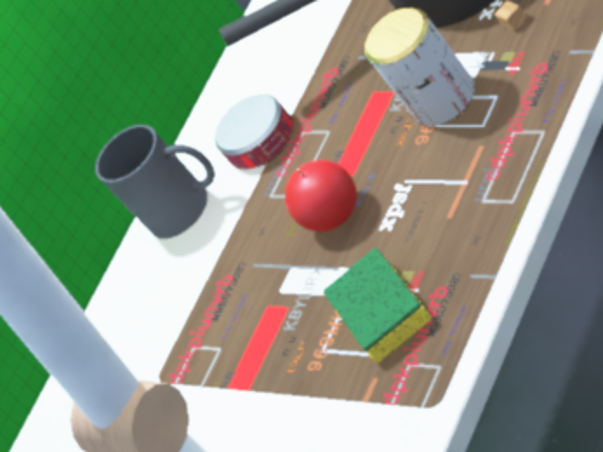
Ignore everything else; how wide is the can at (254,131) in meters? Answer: It measures about 0.08 meters.
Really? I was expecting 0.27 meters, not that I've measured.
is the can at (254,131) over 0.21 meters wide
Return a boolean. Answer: False
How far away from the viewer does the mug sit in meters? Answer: Close to 2.38 meters.
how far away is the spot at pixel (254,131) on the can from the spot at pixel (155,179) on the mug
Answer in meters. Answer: I get 0.12 meters.
